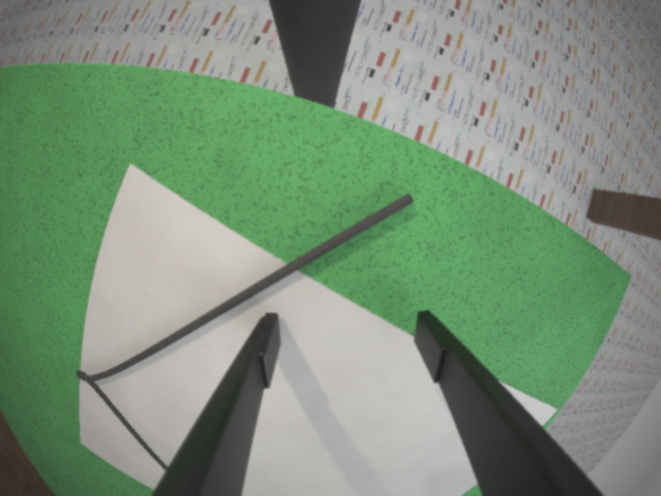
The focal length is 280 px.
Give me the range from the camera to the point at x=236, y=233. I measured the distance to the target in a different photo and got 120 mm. 126 mm
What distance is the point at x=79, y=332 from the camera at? 136 mm
